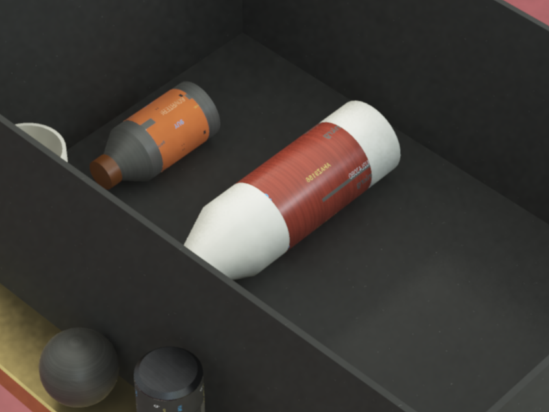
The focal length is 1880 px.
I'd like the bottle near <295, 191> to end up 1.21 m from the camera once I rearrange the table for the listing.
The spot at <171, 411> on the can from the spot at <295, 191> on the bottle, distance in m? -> ~0.3 m.
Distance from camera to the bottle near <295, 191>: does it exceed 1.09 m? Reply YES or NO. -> YES.
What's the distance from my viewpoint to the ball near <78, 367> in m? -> ~1.54 m.
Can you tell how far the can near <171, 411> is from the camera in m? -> ~1.44 m.
